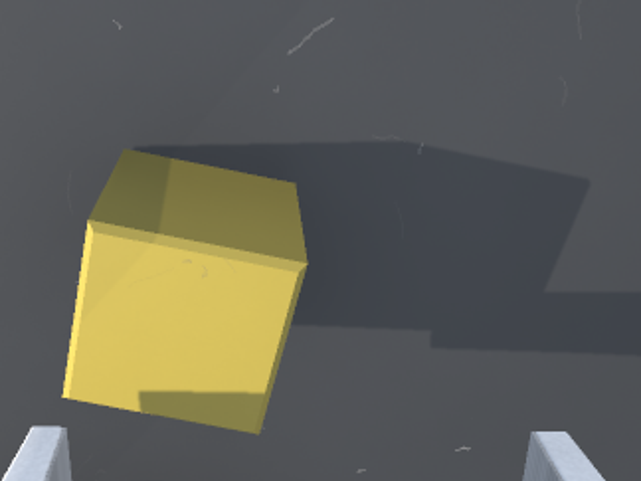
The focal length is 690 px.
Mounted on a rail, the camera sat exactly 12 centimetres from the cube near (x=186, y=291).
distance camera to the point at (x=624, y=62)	15 centimetres
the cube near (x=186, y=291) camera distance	12 centimetres
